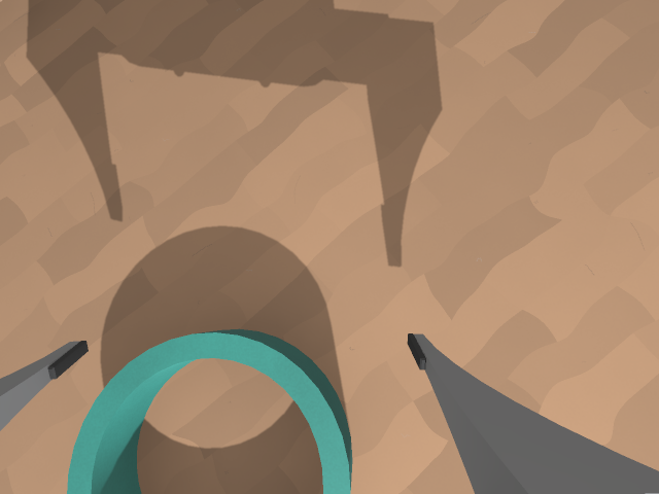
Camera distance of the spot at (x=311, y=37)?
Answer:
16.6 centimeters.
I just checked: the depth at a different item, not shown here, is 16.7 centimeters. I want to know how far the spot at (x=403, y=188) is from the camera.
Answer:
14.9 centimeters.
